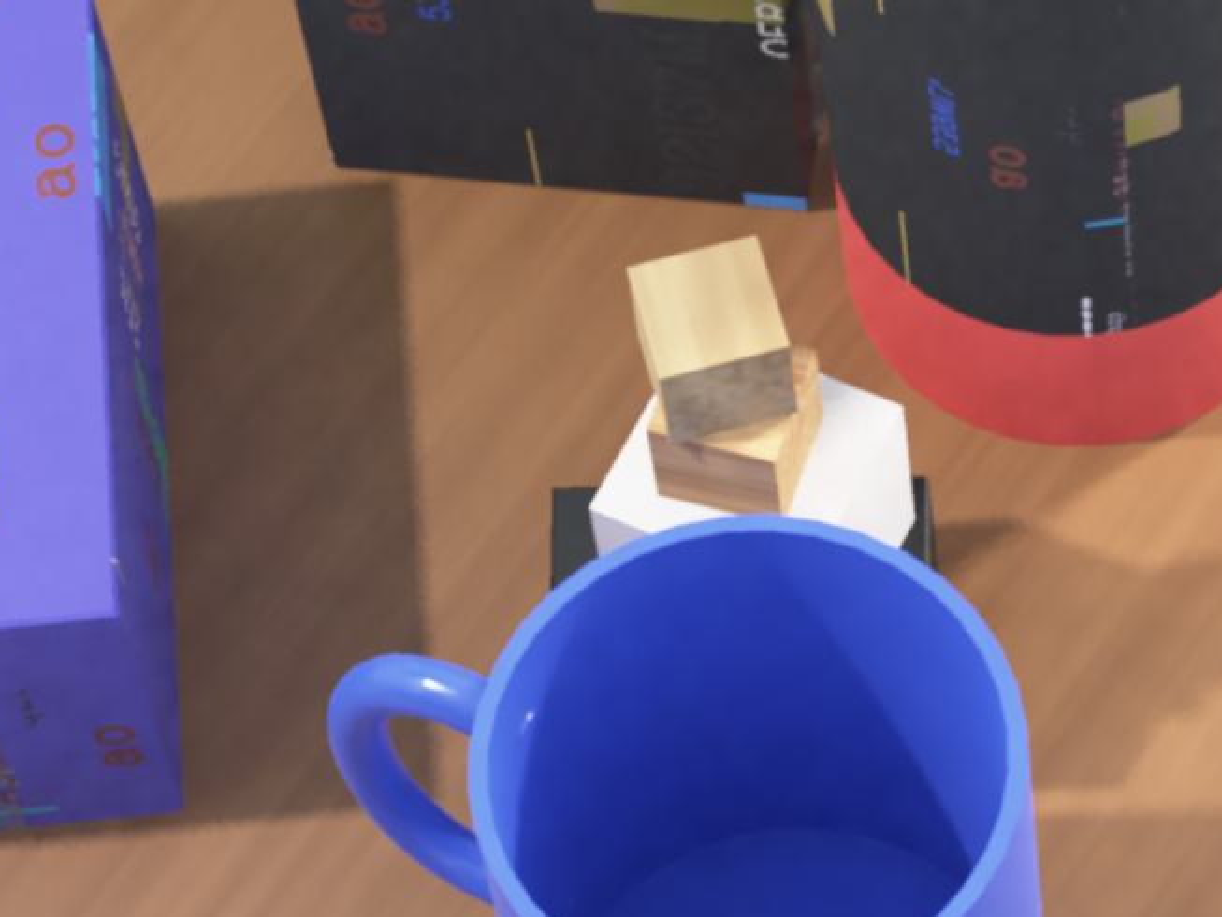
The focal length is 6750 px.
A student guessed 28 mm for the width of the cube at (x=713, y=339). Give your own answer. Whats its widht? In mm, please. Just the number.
23
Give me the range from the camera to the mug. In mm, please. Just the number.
1195
